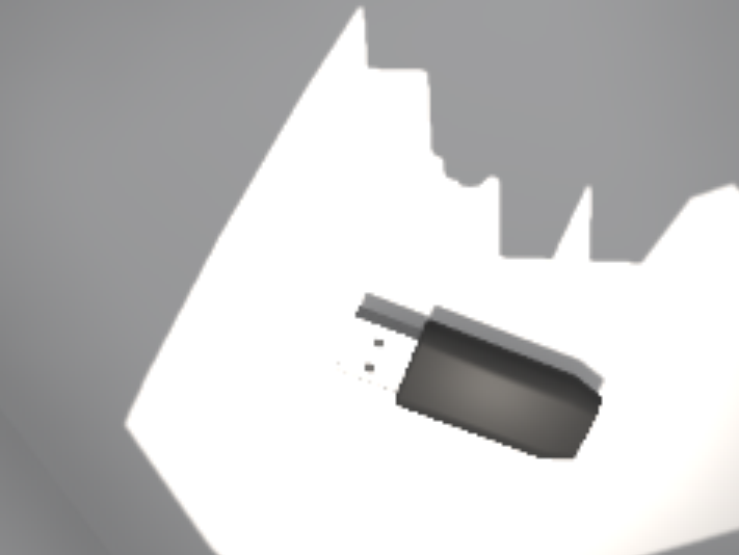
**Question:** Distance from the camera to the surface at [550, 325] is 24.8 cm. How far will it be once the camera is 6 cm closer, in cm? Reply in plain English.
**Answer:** That would be 18.8 cm.

